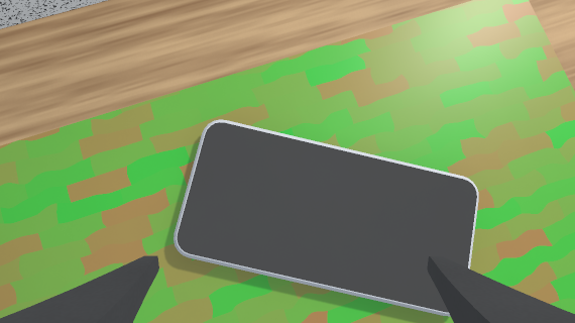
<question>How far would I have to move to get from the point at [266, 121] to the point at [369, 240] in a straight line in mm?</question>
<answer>81</answer>
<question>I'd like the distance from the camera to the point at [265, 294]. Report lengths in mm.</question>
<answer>184</answer>
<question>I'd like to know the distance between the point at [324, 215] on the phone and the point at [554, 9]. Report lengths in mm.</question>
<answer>189</answer>
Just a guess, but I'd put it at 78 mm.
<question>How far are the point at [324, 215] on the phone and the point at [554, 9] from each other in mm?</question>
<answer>189</answer>
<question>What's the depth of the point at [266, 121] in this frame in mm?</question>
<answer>201</answer>
